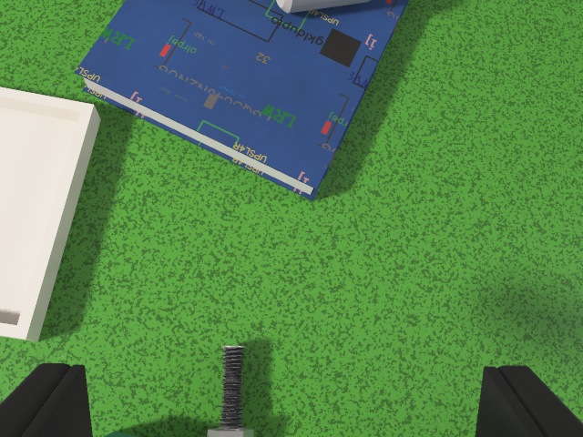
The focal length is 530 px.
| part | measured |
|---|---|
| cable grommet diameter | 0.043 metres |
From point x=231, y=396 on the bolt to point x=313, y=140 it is 0.115 metres.
